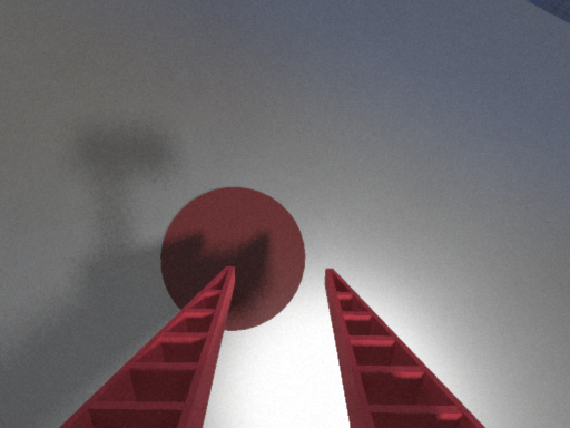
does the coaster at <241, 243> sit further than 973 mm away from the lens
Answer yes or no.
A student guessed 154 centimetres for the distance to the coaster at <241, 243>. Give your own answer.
no

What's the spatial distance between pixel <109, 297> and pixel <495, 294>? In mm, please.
approx. 294 mm

